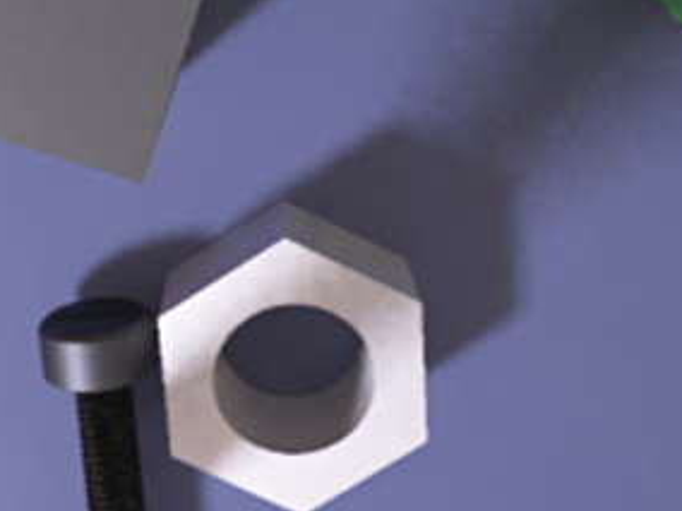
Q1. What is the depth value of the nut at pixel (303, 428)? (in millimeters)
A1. approx. 170mm

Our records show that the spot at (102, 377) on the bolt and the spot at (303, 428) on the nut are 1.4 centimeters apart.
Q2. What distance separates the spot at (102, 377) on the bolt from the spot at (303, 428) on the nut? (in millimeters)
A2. 14mm

